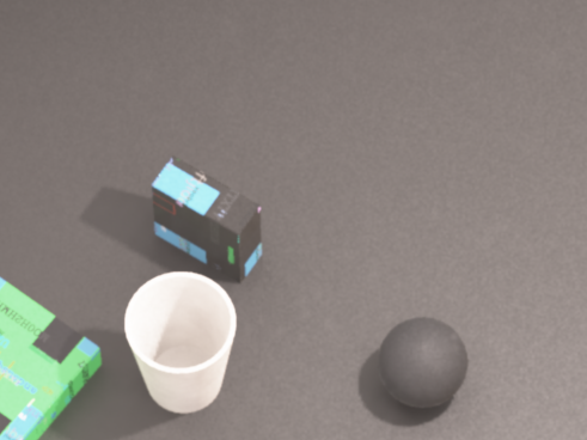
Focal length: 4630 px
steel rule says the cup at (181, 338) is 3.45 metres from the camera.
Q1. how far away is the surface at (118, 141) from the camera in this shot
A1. 3.54 metres

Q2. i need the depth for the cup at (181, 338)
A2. 3.45 metres

